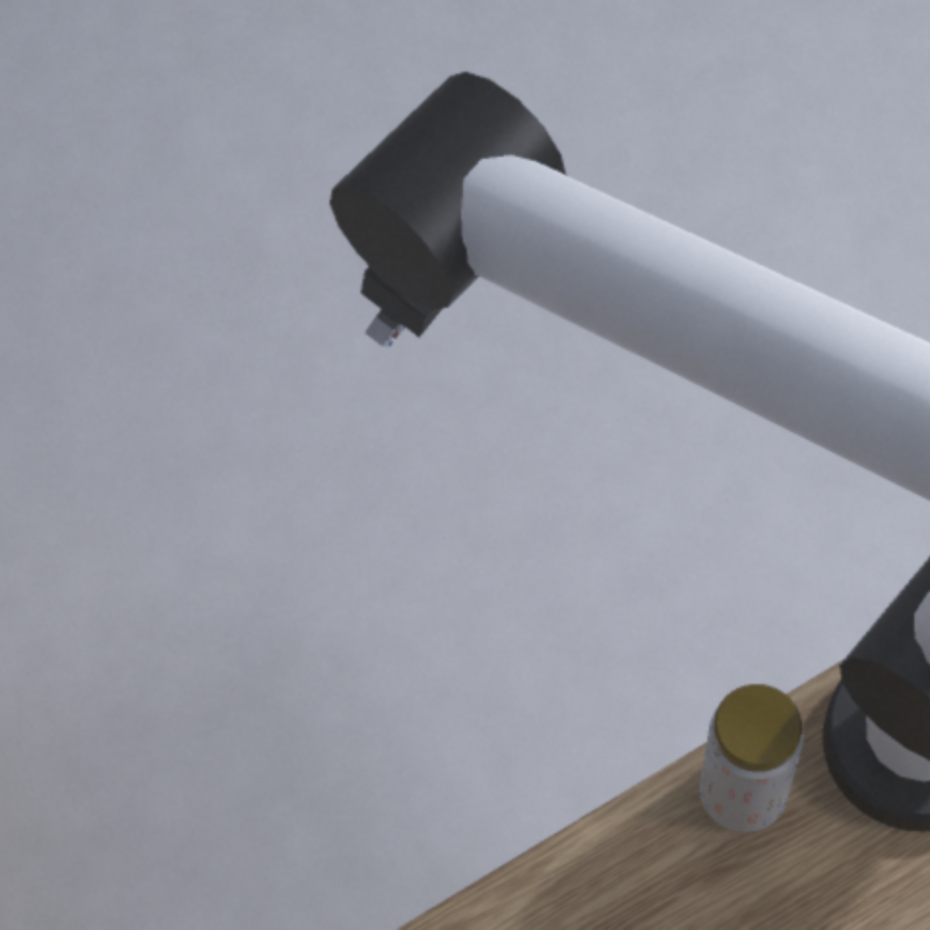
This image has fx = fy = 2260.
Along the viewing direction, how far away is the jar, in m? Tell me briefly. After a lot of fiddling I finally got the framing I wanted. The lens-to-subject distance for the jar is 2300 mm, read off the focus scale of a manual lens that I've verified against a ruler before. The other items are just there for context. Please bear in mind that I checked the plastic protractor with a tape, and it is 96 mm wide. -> Using the given value, 2.3 meters.
